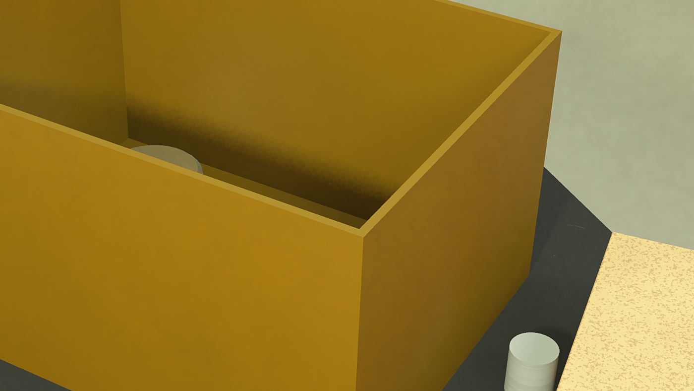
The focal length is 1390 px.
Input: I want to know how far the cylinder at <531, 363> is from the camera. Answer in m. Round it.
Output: 0.97 metres.
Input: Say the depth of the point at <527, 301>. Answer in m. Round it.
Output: 1.09 metres.
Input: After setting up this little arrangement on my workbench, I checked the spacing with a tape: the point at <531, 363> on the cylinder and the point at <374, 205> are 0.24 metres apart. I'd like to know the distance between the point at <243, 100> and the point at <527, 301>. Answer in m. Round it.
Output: 0.29 metres.
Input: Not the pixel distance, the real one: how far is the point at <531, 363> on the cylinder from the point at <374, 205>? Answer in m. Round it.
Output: 0.24 metres.
